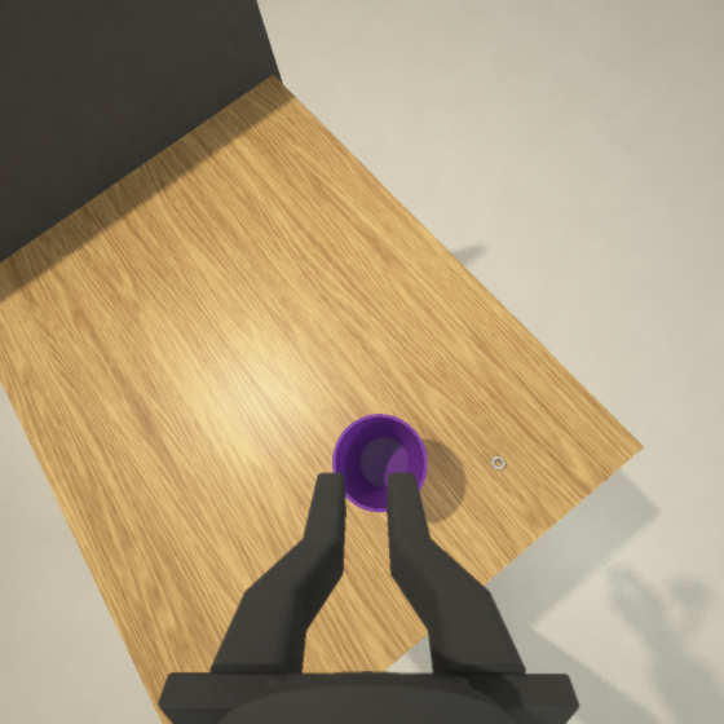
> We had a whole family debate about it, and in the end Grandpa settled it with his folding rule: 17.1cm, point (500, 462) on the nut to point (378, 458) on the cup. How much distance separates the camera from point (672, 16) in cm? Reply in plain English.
The depth is 186.7cm.
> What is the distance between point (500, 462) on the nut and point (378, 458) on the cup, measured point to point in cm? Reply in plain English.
Using the given value, 17.1cm.
